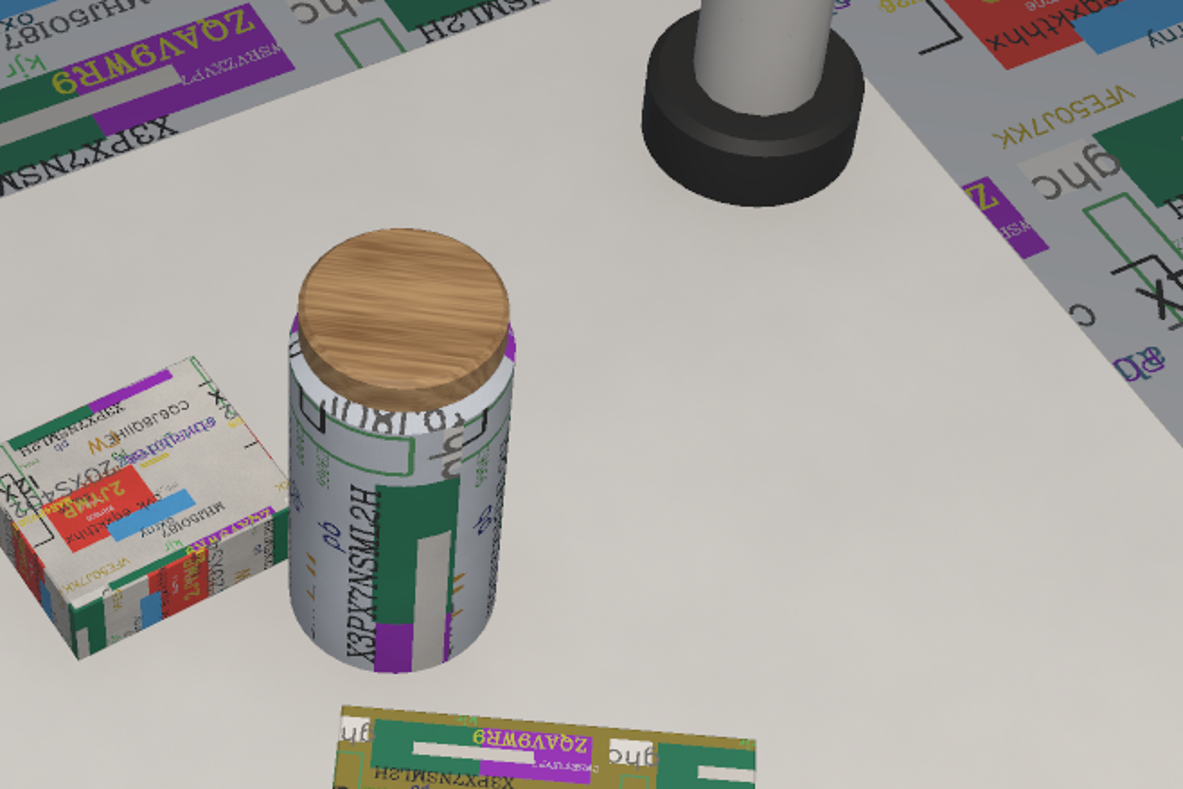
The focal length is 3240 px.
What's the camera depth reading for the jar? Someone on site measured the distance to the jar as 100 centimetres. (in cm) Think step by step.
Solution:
Depth = 100.0 cm (your figure)
Answer: 100.0 cm
